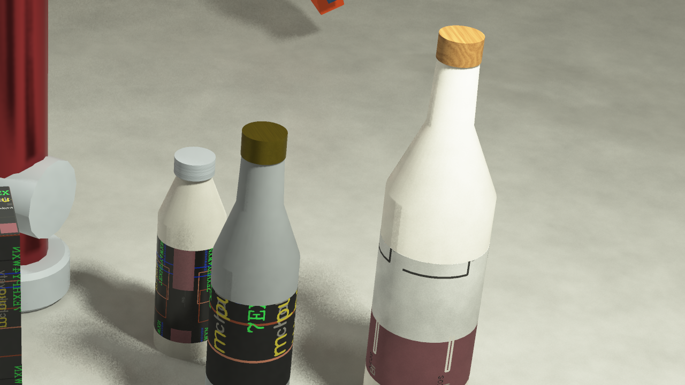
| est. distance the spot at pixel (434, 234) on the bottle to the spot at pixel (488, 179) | 53 millimetres |
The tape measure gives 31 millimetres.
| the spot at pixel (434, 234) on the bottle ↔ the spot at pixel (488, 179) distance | 31 millimetres |
